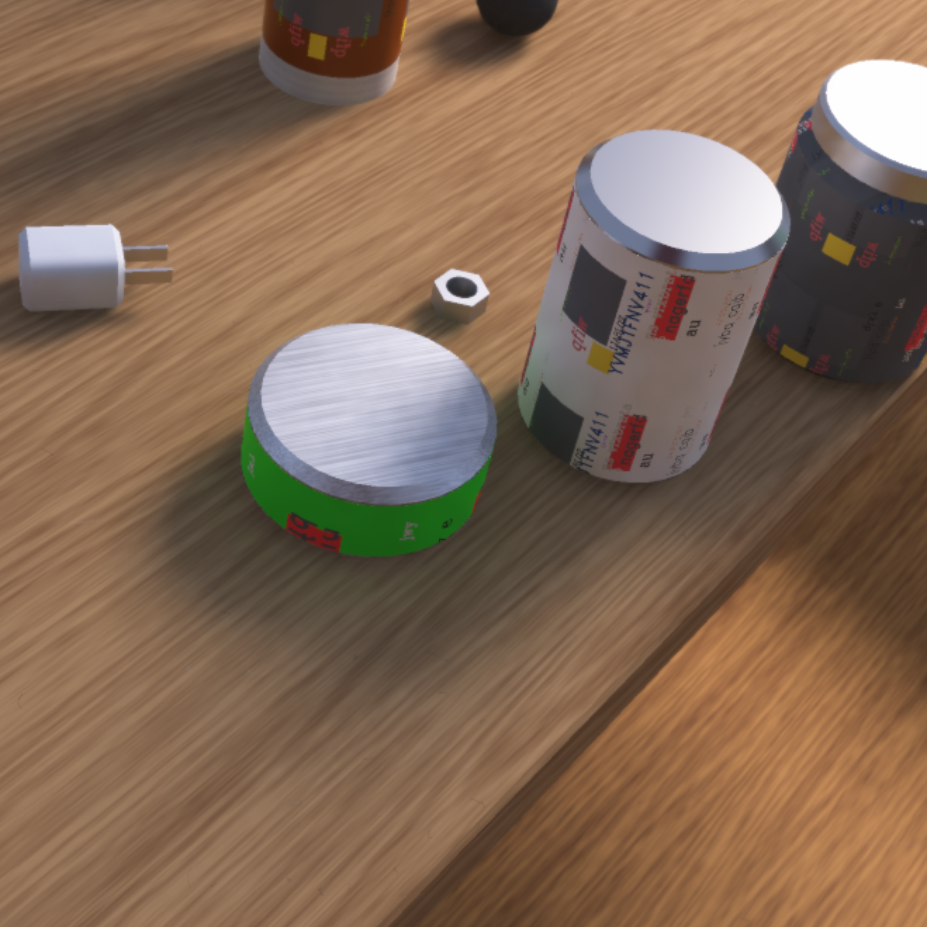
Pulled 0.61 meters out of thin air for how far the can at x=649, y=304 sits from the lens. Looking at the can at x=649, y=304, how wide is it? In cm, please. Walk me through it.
Distance from the camera ≈ 58.3 cm
Endpoints: (549, 274), (747, 340)
Apparent span = sqrt((747 - 549)^2 + (340 - 274)^2) = 209 px
Focal length ≈ 1710 px
True span = distance from the camera * apparent span / focal length = 58.3 * 209 / 1710 = 7.1 cm
